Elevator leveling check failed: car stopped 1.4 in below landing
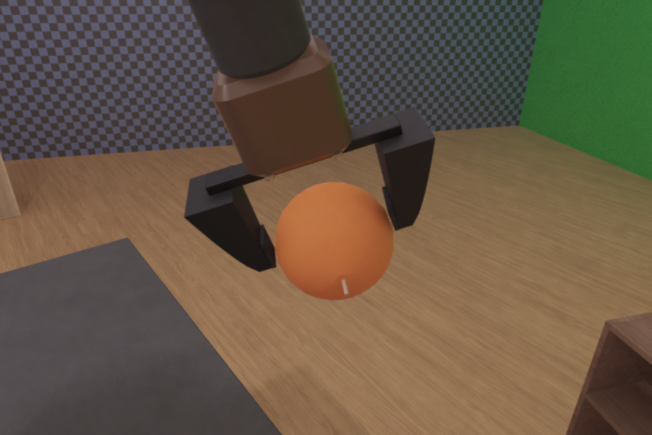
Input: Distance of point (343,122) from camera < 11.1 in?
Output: Yes
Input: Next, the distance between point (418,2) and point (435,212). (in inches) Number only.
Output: 73.9
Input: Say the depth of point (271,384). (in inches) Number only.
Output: 55
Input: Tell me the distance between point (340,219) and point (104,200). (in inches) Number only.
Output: 106.7
